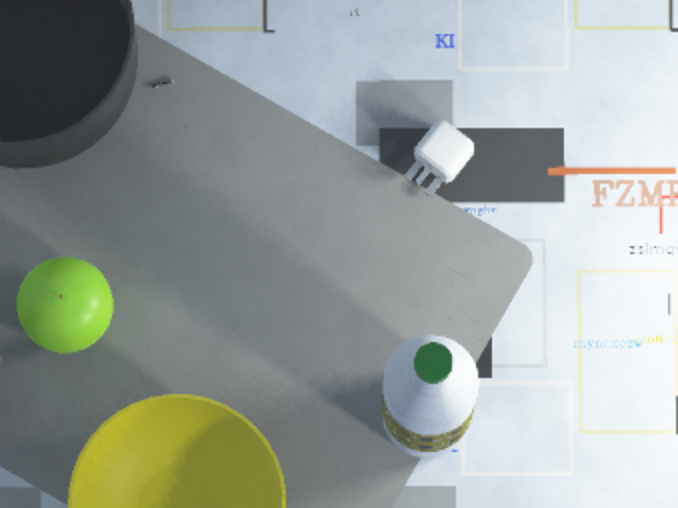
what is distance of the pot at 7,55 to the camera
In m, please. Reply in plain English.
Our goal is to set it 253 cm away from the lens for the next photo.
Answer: Its depth is about 3.38 metres.
